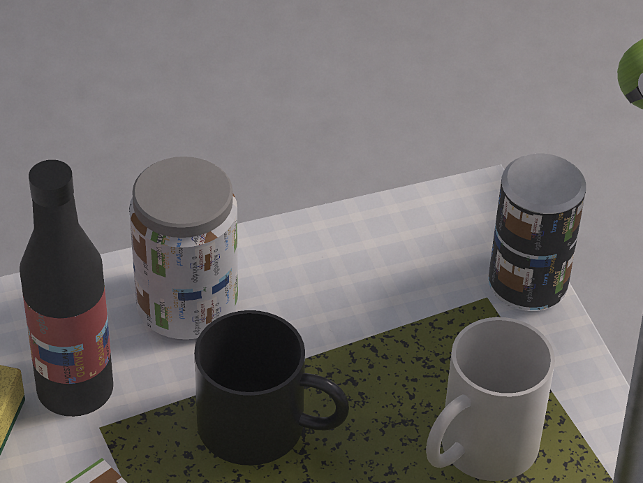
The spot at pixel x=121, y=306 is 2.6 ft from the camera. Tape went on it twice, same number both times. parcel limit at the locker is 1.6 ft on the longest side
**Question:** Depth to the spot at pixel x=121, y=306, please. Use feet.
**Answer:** Using the given value, 2.6 ft.

